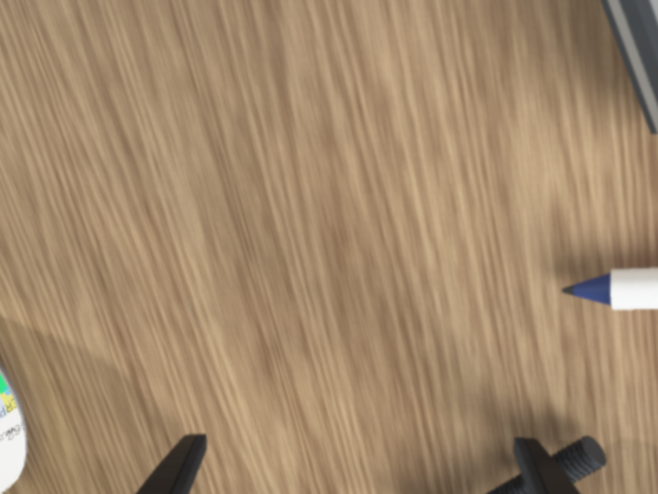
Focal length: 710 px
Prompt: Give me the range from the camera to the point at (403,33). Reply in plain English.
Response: The depth of the point at (403,33) is 5.7 inches.

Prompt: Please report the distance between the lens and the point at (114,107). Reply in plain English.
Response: Seen from the camera, the point at (114,107) lies at a depth of 7.1 inches.

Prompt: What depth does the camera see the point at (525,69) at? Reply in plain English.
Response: The distance between the lens and the point at (525,69) is 5.5 inches.

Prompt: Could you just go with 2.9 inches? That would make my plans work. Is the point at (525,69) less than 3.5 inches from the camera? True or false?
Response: False.

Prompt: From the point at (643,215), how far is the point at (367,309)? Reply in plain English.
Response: The point at (643,215) and the point at (367,309) are 2.6 inches apart.

